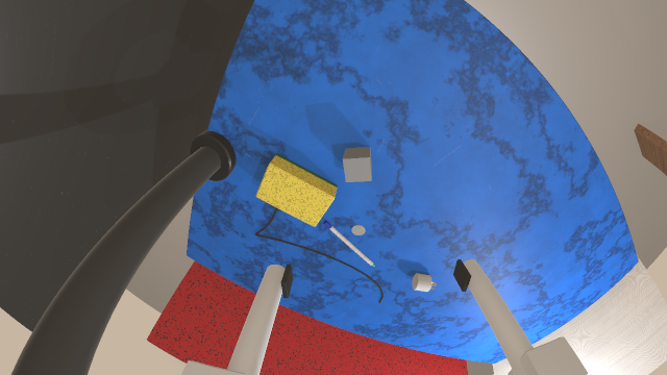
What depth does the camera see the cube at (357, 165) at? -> 345 millimeters.
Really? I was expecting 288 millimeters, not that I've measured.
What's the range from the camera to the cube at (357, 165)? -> 345 millimeters.
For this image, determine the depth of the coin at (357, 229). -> 453 millimeters.
